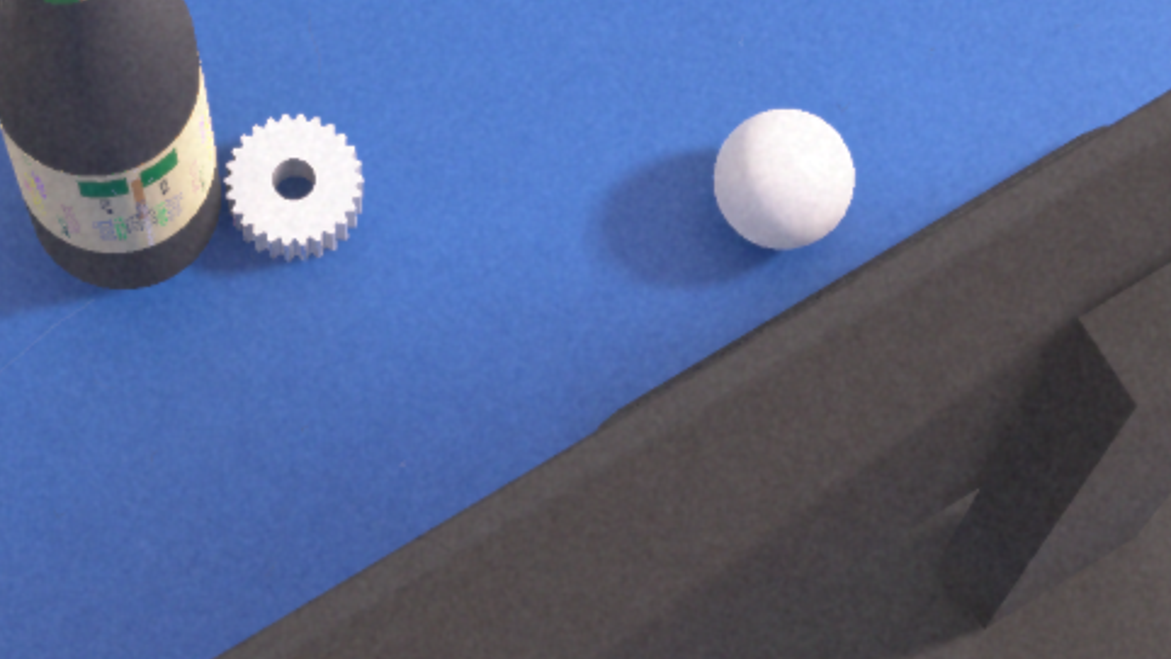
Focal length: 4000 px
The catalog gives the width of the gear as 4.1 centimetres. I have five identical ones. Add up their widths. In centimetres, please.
20.5

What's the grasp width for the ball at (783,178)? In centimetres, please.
4.2

